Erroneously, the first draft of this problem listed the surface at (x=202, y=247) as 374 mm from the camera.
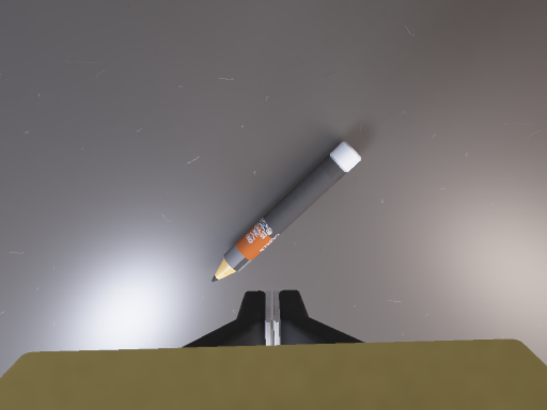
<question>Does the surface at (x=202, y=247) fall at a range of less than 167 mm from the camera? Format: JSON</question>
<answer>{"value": false}</answer>
